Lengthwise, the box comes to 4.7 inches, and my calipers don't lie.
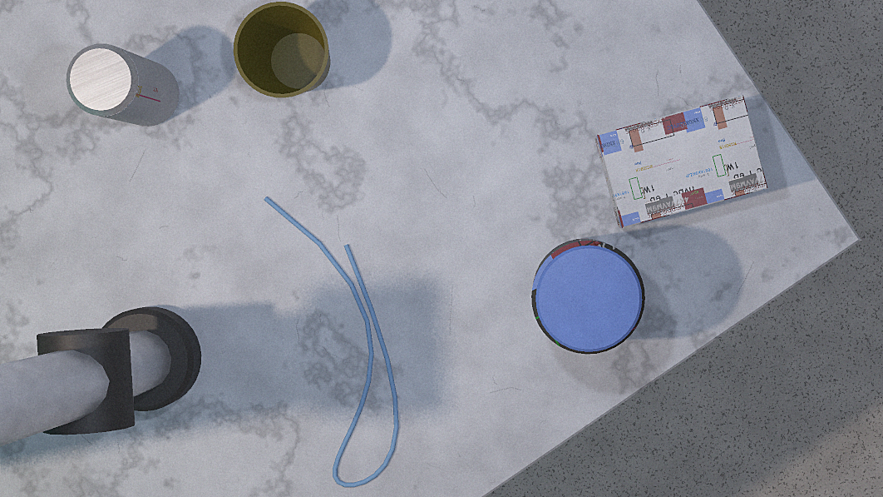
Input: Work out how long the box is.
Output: 4.7 inches end to end.
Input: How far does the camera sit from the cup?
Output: Depth: 48.6 inches.
